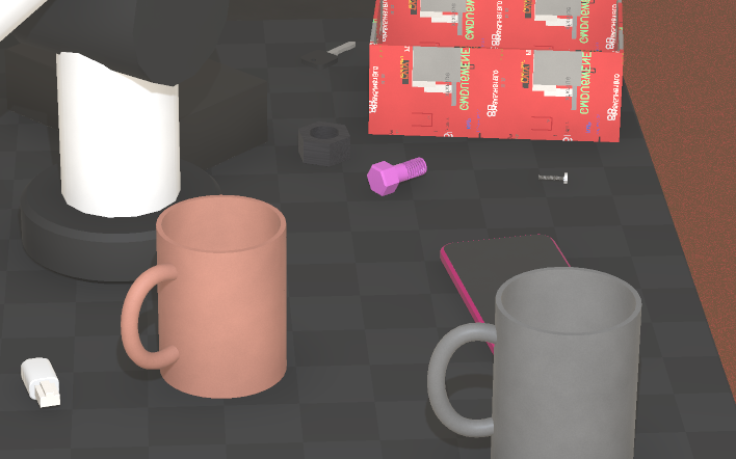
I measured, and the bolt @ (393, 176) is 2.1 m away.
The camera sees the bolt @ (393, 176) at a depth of 2.1 m.
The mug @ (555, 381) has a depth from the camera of 1.73 m.
